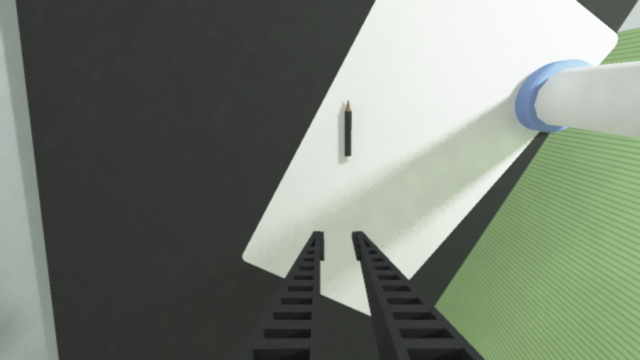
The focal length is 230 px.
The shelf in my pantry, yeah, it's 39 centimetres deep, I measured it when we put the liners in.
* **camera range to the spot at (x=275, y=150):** 35 centimetres
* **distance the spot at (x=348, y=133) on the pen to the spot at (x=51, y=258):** 59 centimetres
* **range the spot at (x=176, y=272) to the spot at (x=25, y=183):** 31 centimetres
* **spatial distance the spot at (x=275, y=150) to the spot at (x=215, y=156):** 9 centimetres
